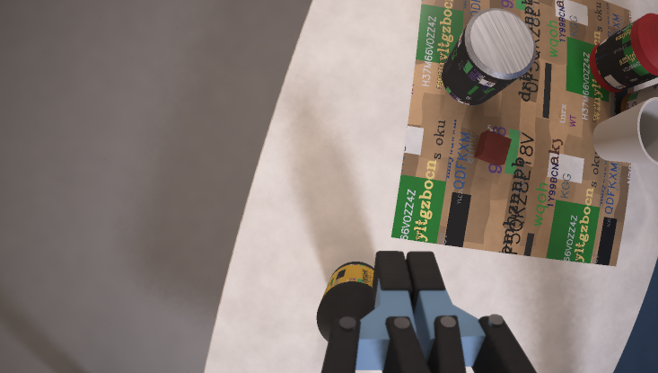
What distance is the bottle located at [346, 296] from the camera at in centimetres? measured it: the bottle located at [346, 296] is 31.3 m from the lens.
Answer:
That 31.3 m doesn't fit this picture. I'd estimate 31.3 centimeters.
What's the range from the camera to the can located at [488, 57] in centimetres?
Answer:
29.1 centimeters.
